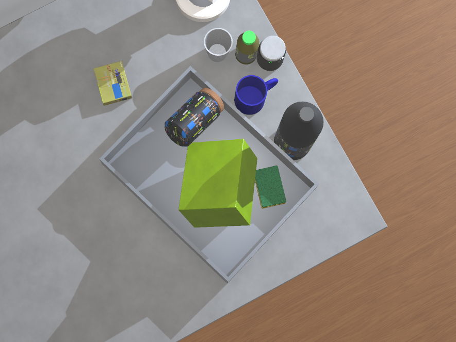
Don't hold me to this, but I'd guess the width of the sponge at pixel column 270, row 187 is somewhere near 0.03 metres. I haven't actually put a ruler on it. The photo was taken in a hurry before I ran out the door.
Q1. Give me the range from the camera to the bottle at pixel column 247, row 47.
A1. 2.37 metres.

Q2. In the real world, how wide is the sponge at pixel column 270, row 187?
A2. 0.06 metres.

